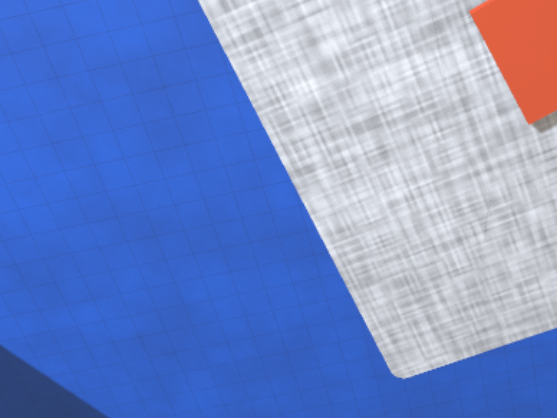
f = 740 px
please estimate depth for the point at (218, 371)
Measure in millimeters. 543mm
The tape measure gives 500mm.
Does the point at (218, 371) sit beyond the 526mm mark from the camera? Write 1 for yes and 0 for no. 0
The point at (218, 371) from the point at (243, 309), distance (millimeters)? 55mm
